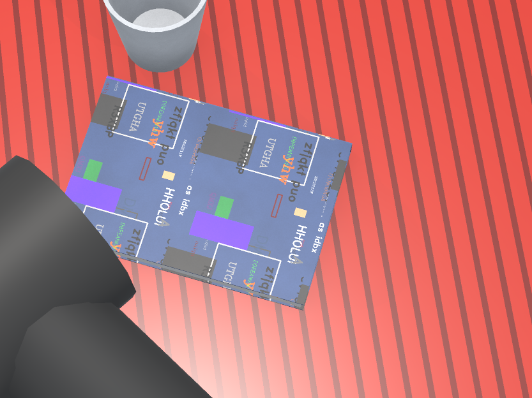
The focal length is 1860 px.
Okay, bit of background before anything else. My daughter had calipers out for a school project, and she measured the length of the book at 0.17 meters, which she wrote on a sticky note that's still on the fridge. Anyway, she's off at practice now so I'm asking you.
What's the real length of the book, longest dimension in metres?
0.17 meters end to end.

